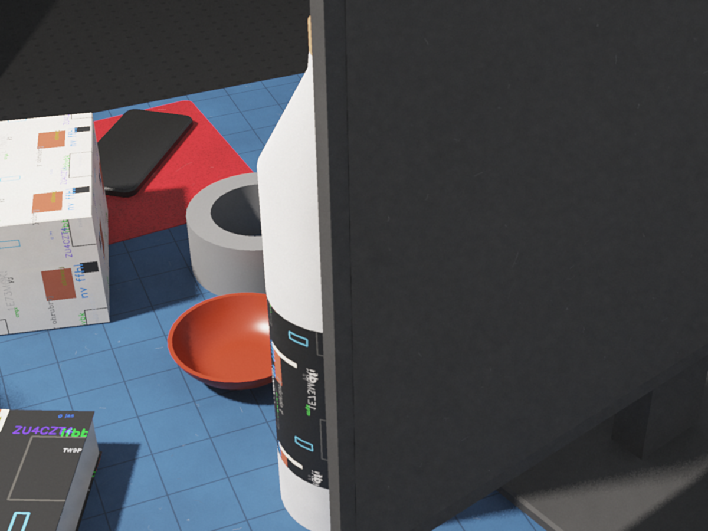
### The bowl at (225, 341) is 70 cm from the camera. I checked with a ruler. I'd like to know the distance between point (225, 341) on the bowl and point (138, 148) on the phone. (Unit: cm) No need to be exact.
24 cm.

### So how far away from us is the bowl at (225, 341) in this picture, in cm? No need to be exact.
70 cm.

